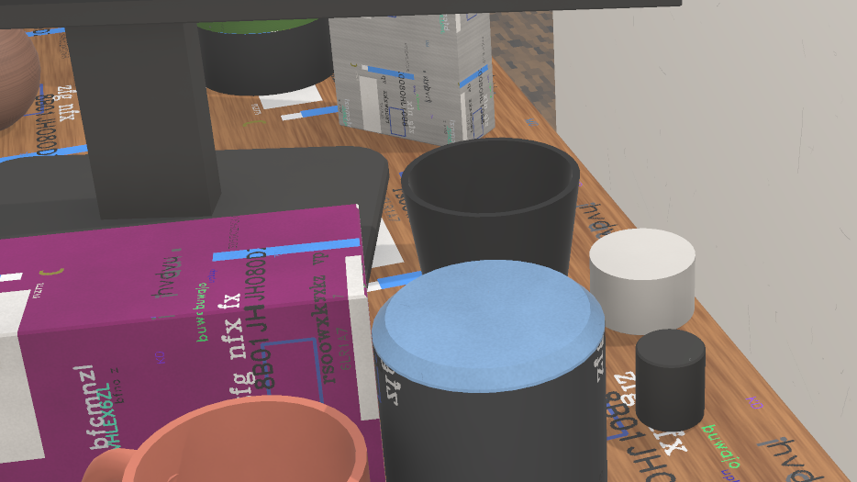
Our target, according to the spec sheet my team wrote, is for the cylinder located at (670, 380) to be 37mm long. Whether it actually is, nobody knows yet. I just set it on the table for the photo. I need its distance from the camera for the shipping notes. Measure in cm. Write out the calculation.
Actual size ≈ 3.9 cm
Edge pixels: (670, 329), (670, 431)
Size in pixels = 431 − 329 = 102 px
Focal length ≈ 1430 px
Distance = focal length × actual size / size in pixels = 1430 × 3.9 / 102 = 54.7 cm
